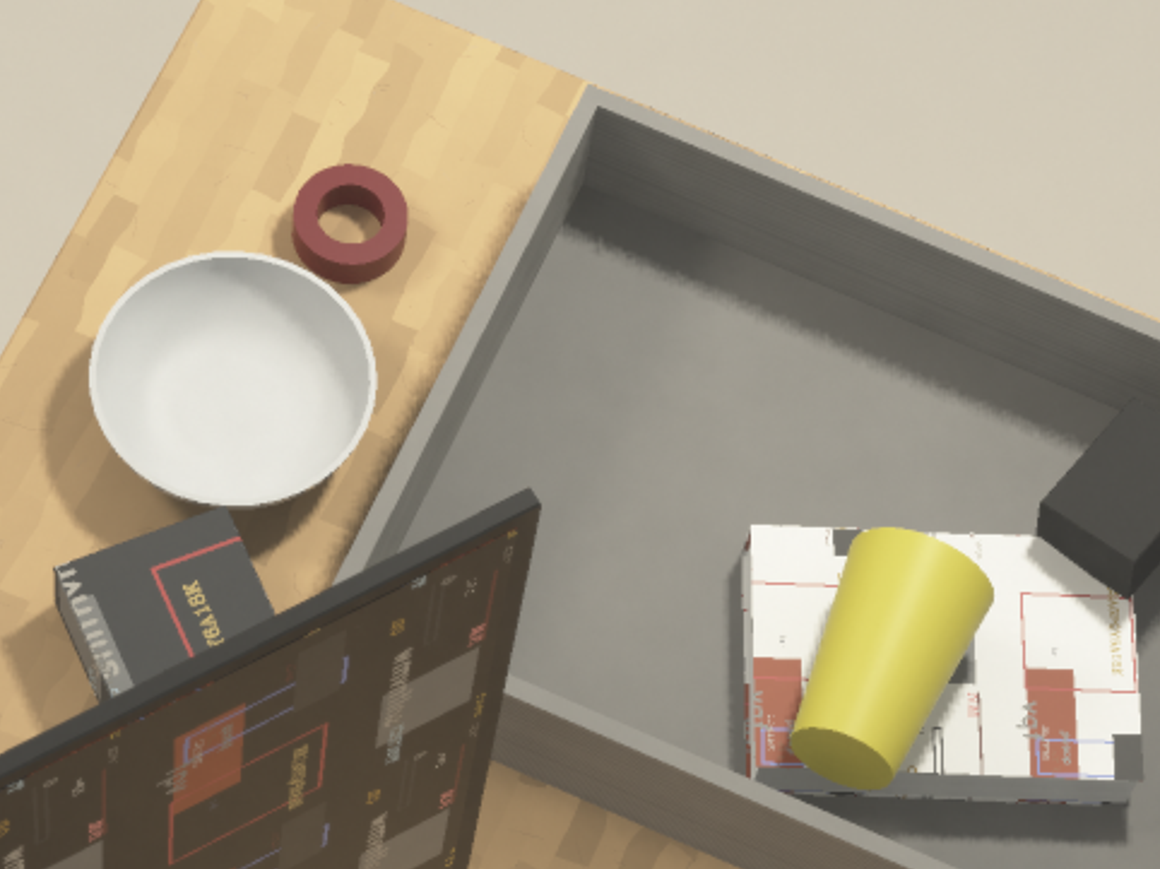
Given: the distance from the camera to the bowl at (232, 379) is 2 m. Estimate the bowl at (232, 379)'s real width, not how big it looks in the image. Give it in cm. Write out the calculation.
Distance: about 200.0 cm (as stated)
Endpoints: (137, 284), (328, 475)
Size in the image = sqrt((328 - 137)^2 + (475 - 284)^2) = 270 px
Focal length: about 4280 px
Physical size = distance * size in the image / focal length = 200.0 * 270 / 4280 = 12.6 cm
